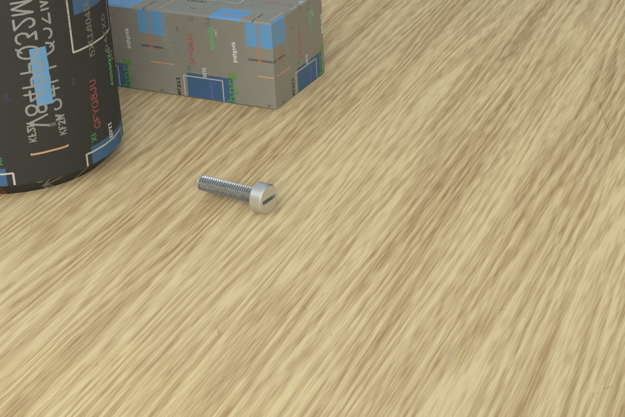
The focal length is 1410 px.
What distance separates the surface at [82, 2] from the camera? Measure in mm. Maybe 520 millimetres.
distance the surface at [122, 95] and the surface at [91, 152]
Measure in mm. My estimate is 87 millimetres.
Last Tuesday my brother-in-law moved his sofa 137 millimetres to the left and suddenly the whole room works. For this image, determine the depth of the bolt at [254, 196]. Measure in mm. The camera is 505 millimetres from the bolt at [254, 196].
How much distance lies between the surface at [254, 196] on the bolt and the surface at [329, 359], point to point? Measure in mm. About 101 millimetres.
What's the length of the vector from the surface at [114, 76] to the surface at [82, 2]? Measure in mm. That's roughly 42 millimetres.
